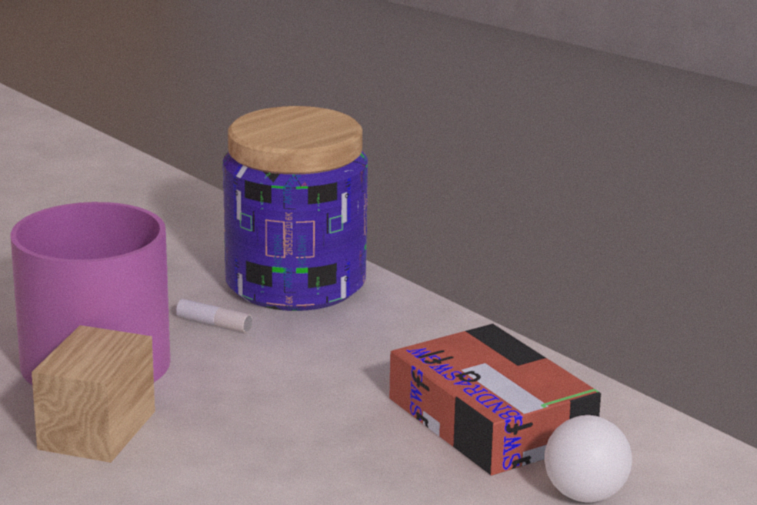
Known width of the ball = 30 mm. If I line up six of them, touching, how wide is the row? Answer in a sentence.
That would be 180 mm.

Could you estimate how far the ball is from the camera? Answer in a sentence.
The distance from the camera to the ball is 627 mm.

